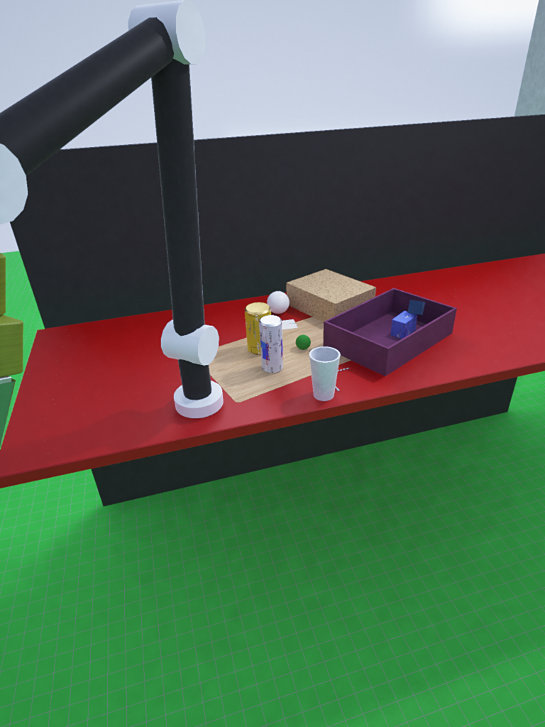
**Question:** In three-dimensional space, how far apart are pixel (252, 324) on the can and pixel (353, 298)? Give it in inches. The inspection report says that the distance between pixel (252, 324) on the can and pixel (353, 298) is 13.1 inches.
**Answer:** 13.1 inches

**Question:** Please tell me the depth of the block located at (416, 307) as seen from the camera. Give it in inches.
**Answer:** 48.9 inches

